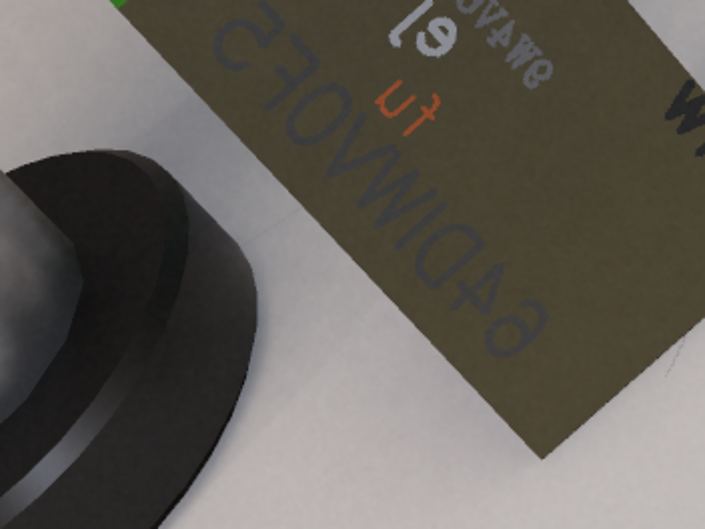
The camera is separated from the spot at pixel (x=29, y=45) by 44.9 inches.
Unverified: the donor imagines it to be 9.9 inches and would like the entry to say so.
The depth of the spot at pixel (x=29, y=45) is 44.9 inches.
